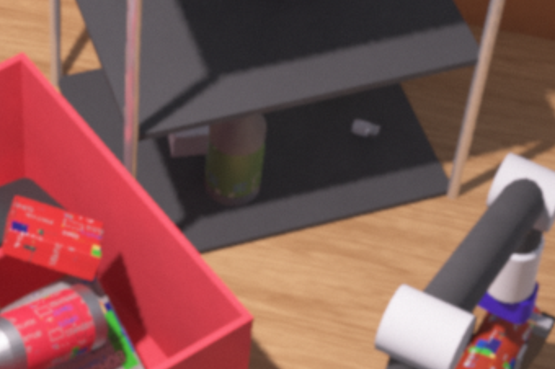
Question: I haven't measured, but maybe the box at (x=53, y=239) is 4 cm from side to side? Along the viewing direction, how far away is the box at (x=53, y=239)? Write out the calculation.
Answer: Real size ≈ 9.6 cm
Opposite edges: (7, 223), (101, 253)
Size in pixels = √((101 - 7)² + (253 - 223)²) = 99 px
Focal length ≈ 2070 px
Distance = focal length × real size / size in pixels = 2070 × 9.6 / 99 = 200.7 cm
